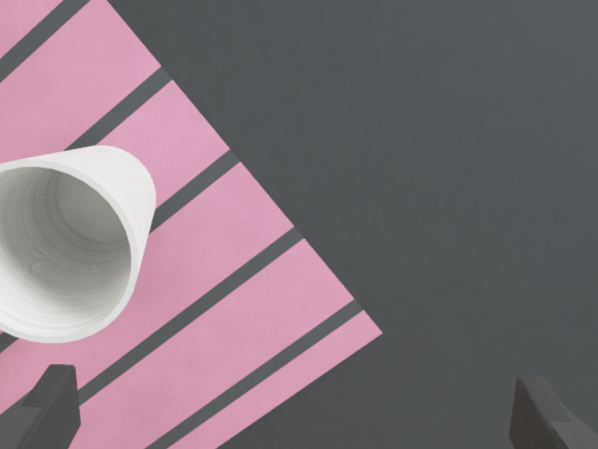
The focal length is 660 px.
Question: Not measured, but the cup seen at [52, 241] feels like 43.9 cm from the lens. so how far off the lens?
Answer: roughly 35 cm

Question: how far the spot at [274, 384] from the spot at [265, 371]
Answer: roughly 1.1 cm

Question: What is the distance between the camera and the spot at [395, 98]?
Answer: roughly 35.8 cm

